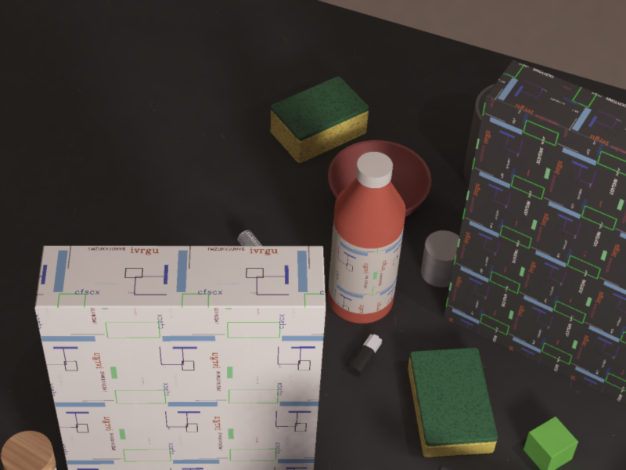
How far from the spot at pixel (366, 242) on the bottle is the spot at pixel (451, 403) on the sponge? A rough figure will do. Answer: 0.16 metres.
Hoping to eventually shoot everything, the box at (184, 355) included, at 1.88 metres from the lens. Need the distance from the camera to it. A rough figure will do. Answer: 0.91 metres.
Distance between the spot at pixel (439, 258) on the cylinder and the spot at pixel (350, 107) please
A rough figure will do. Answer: 0.21 metres.
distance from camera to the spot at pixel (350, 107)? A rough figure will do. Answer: 1.35 metres.
